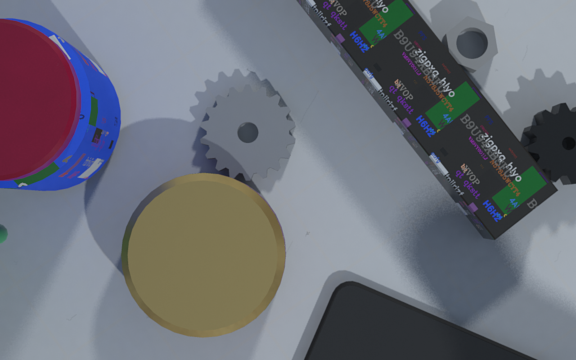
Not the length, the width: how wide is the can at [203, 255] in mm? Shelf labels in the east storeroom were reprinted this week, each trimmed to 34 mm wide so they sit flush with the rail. 84 mm
